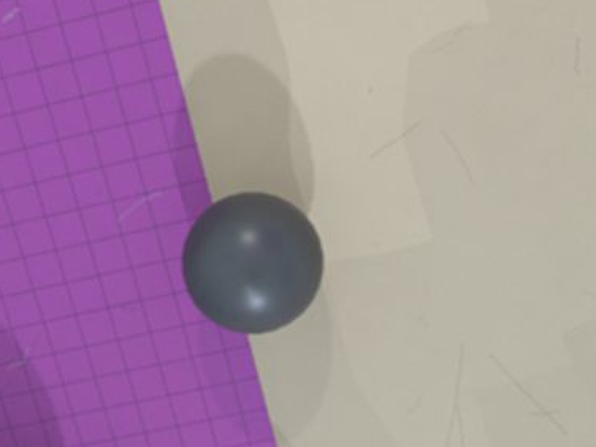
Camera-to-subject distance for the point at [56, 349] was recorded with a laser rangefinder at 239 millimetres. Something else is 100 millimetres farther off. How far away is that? It works out to 339 millimetres.
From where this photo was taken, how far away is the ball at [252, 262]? The camera is separated from the ball at [252, 262] by 197 millimetres.
